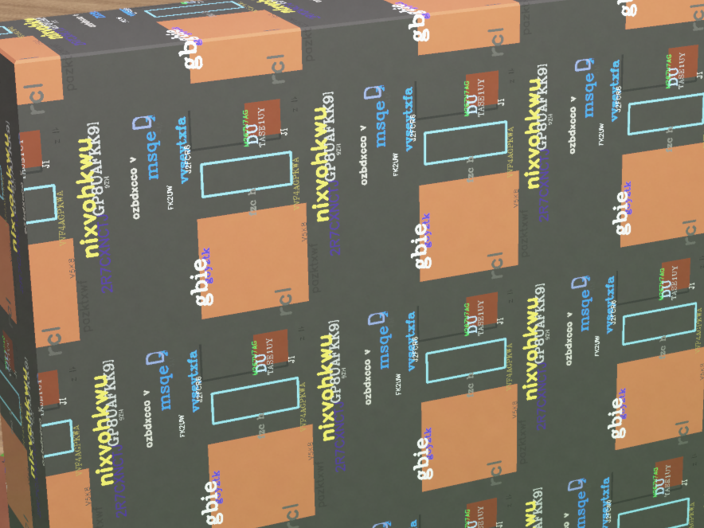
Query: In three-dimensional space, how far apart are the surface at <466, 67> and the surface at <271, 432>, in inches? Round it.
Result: 5 inches
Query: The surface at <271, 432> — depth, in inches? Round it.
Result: 25 inches
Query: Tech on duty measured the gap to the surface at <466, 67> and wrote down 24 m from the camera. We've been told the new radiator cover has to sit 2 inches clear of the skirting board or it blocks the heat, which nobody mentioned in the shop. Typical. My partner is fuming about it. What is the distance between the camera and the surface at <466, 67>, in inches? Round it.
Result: That 24 m doesn't fit this picture. I'd estimate 24 inches.
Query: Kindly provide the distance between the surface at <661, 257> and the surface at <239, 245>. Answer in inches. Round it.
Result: 6 inches
